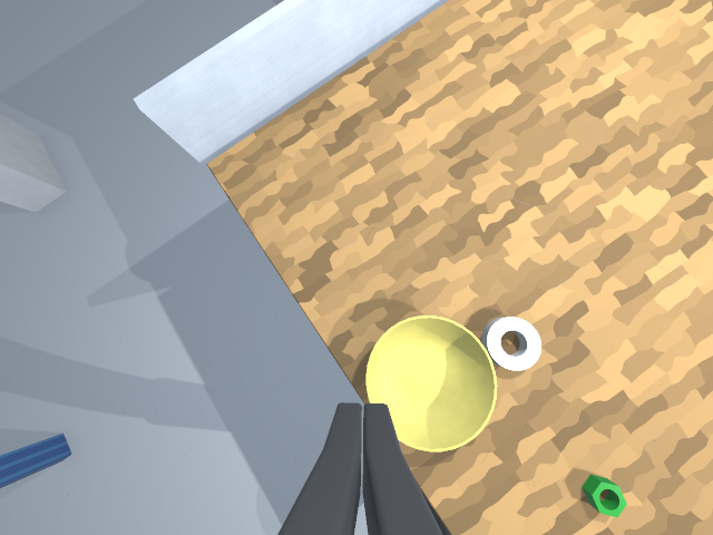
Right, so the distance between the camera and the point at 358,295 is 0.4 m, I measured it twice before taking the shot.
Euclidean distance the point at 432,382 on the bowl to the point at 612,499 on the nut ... 0.233 m
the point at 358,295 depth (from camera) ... 0.4 m
